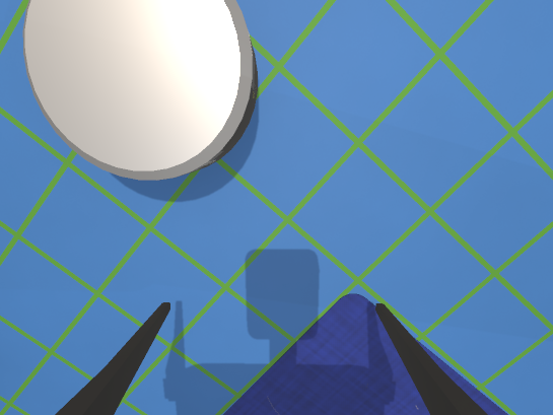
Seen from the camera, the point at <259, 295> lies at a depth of 16.4cm.
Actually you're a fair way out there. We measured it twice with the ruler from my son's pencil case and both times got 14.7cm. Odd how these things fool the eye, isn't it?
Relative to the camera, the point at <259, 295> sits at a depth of 14.7cm.
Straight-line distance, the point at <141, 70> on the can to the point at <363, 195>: 9.9cm.
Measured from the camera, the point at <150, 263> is 14.4cm away.
